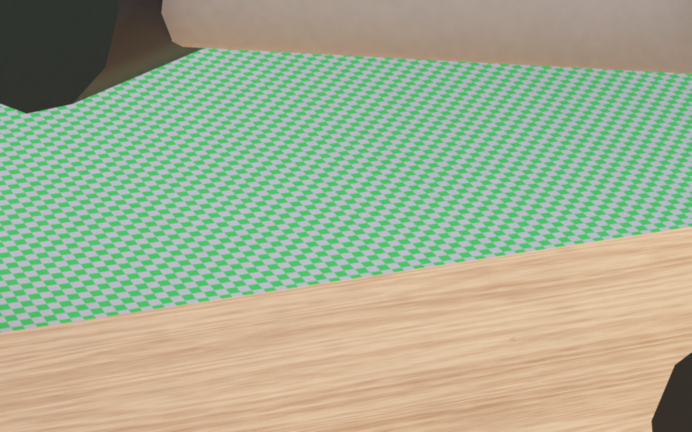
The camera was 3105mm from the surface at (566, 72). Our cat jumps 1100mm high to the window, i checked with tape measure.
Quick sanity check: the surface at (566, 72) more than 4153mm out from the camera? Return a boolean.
false
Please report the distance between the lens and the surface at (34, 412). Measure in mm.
849mm from the camera.
